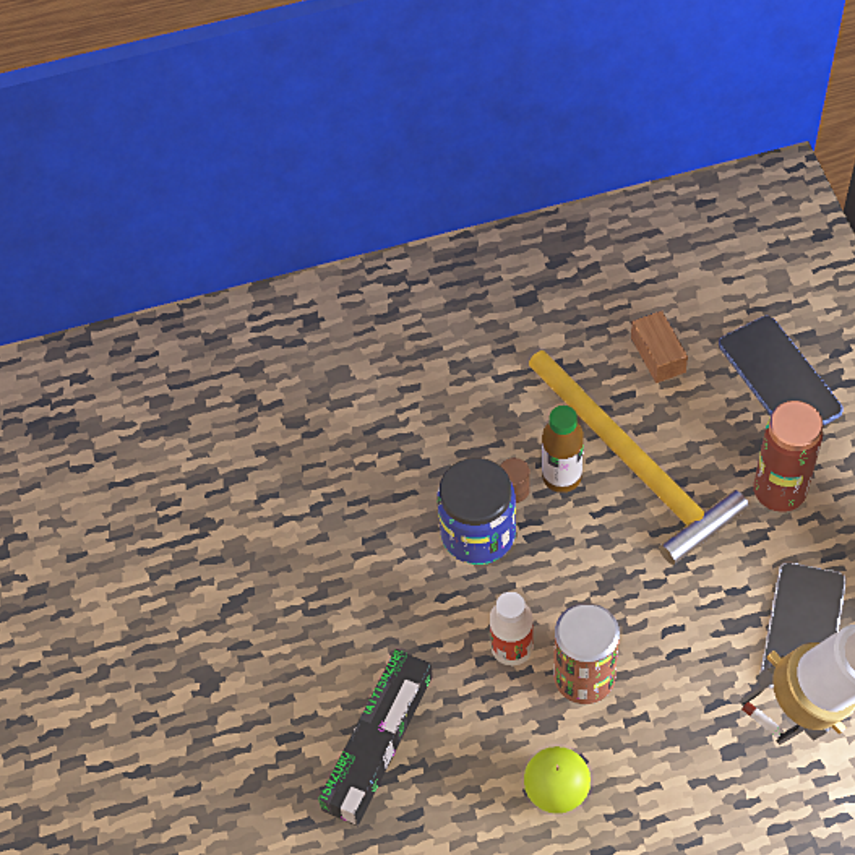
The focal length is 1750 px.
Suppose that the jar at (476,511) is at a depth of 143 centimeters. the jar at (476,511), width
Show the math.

Distance = 143.0 cm (given)
Opposite edges: (438, 514), (515, 507)
Span in the image = sqrt((515 - 438)**2 + (514 - 507)**2) = 77 px
Actual span = distance * span in the image / focal length = 143.0 * 77 / 1750 = 6.3 cm
